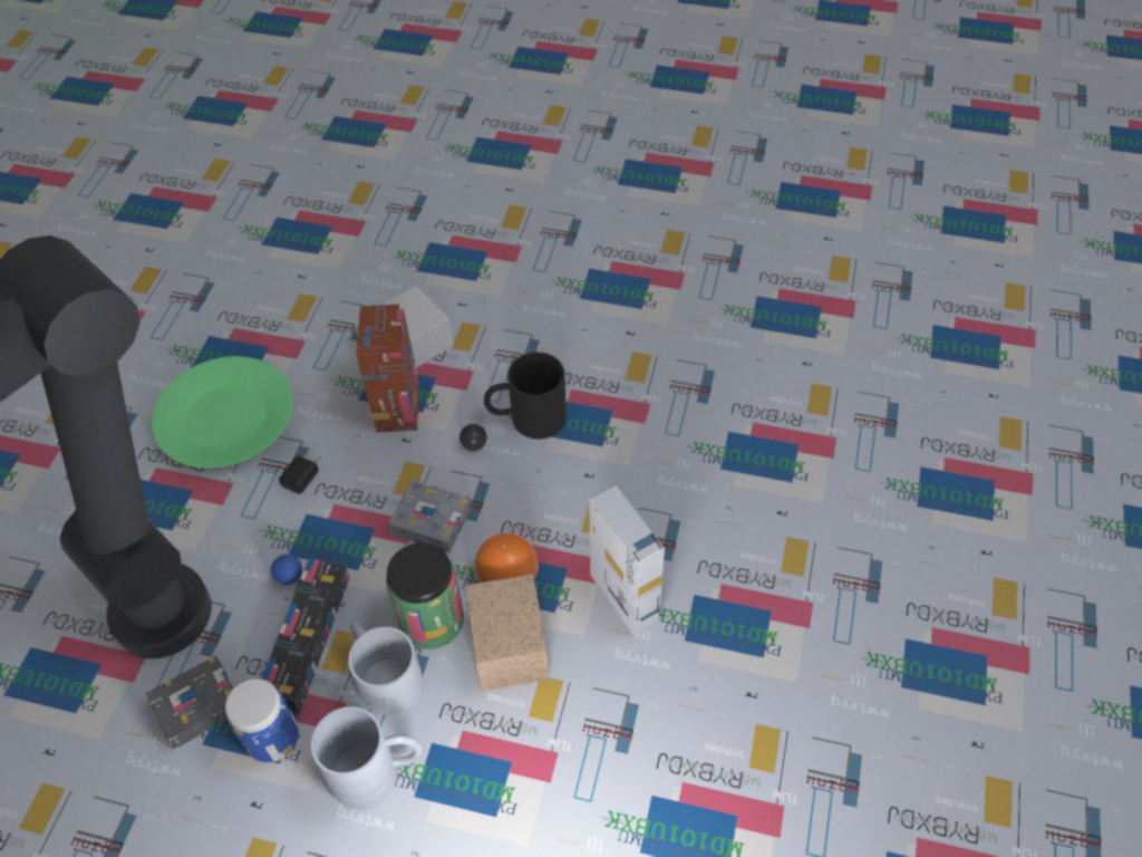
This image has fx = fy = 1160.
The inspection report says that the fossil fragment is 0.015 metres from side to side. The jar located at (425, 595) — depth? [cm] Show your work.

True size: about 7.9 cm
Opposite edges: (392, 604), (458, 587)
Size in pixels = sqrt((458 - 392)^2 + (604 - 587)^2) = 68 px
Depth = focal length * true size / size in pixels = 1160 * 7.9 / 68 = 134.8 cm
